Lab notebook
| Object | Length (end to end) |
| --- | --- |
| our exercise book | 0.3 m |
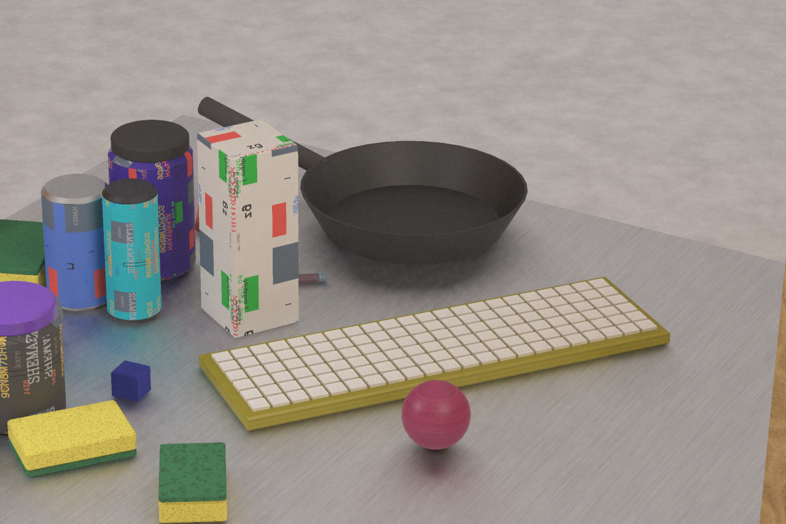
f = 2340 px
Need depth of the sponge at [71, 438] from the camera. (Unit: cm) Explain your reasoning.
Physical span ≈ 10.5 cm
Edges: (12, 450), (131, 426)
Span in the image = √((131 − 12)² + (450 − 426)²) = 121 px
Depth = focal length × physical span ÷ span in the image = 2340 × 10.5 ÷ 121 = 203.1 cm
